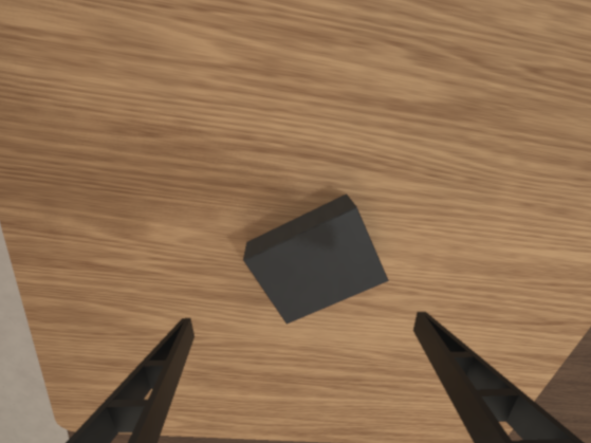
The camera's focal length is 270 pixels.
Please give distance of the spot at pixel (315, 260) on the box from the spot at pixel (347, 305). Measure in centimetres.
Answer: 7
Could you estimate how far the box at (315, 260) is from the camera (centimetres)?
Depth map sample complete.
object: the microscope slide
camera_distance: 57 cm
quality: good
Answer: 16.9
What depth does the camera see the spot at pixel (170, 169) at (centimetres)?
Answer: 16.5
